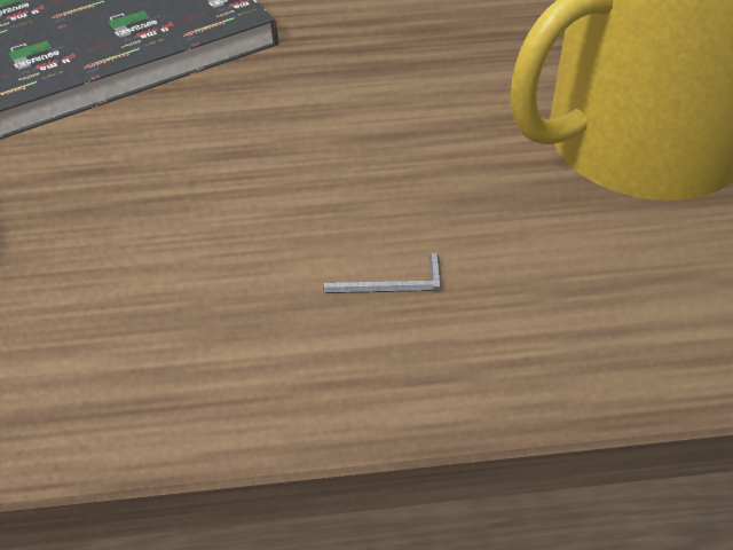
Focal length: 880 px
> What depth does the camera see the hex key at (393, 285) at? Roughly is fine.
34cm
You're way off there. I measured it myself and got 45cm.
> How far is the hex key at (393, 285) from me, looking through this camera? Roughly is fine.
45cm
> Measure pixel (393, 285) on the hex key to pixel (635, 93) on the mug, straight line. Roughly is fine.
16cm
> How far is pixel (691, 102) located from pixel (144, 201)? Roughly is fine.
30cm
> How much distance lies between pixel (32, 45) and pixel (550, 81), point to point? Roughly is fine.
34cm
